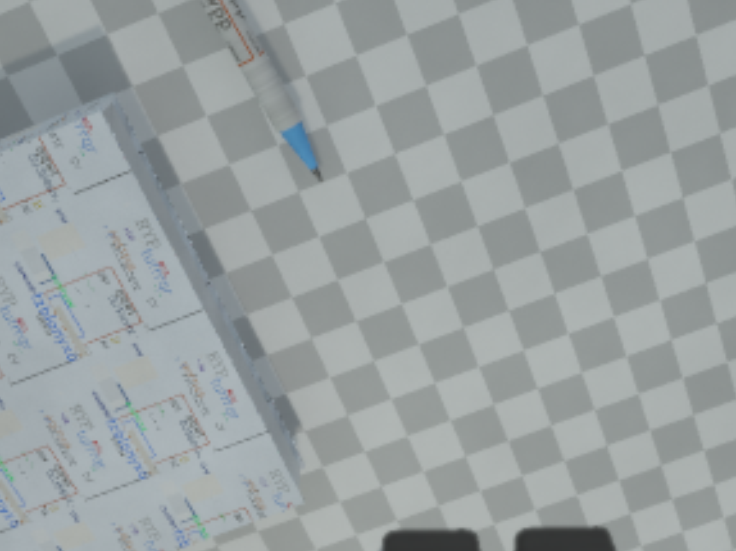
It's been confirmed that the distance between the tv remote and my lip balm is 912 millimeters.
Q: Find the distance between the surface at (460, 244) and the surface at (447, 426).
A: Around 81 millimeters
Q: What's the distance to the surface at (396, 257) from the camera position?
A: Around 370 millimeters
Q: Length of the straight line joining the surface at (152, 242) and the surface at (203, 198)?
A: Around 31 millimeters
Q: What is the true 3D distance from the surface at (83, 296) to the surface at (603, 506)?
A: Around 239 millimeters
